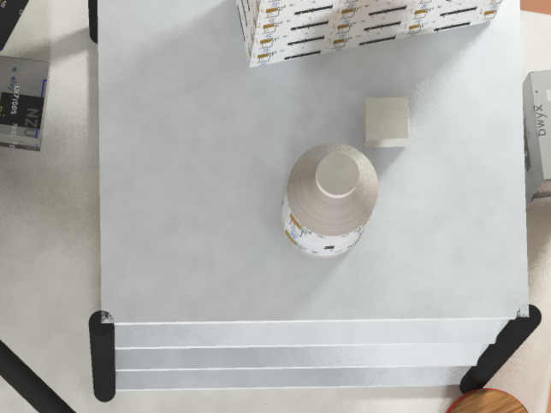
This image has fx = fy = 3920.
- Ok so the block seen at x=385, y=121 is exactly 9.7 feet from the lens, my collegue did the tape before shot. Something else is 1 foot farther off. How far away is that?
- 10.7 feet
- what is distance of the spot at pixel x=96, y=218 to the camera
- 11.4 feet
